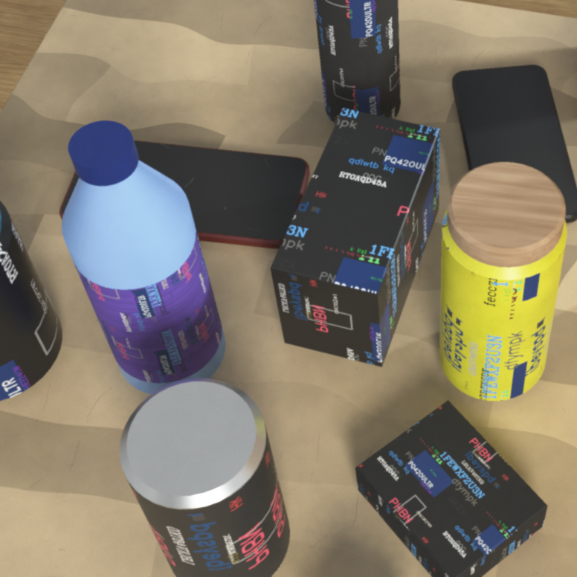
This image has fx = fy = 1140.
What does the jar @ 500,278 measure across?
Approx. 6.1 centimetres.
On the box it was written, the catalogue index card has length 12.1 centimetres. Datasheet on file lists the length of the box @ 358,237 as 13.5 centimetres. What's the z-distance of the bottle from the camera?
Approx. 51.8 centimetres.
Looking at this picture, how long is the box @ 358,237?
13.5 centimetres.
